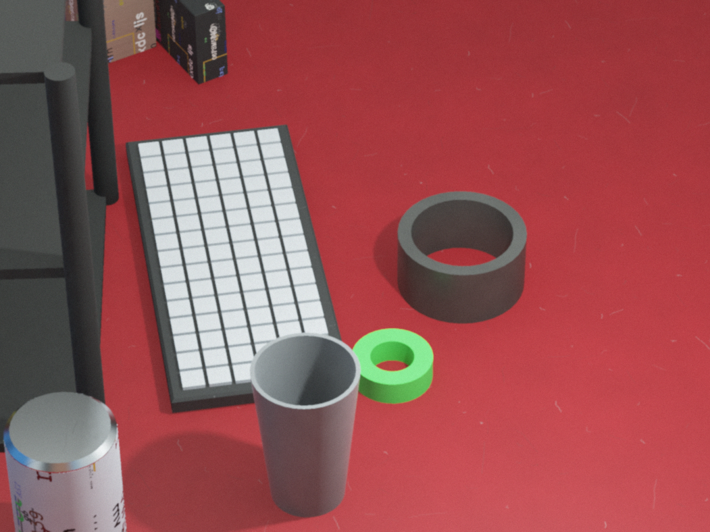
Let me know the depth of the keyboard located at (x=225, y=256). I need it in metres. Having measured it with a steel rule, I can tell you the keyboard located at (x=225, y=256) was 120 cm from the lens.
1.2 metres

